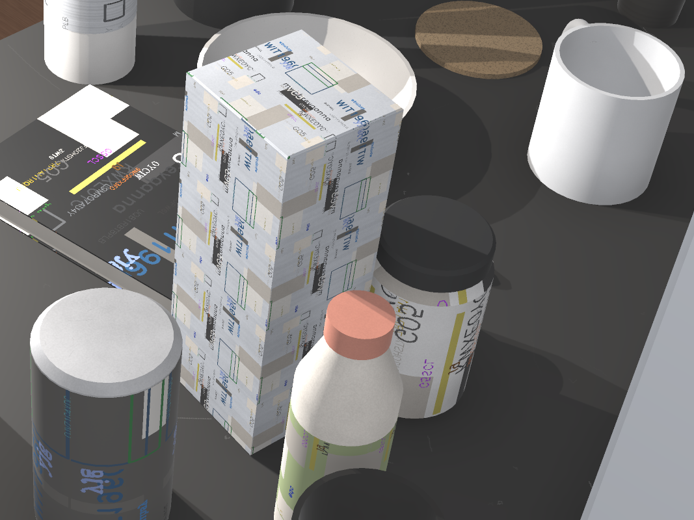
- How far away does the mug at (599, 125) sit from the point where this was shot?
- The mug at (599, 125) sits about 920 millimetres away.
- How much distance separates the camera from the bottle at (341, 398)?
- 659 millimetres, roughly.
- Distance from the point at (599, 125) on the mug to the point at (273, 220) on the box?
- Estimated: 319 millimetres.
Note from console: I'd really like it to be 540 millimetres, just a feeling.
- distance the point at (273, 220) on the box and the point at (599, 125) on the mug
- Around 319 millimetres, point to point.
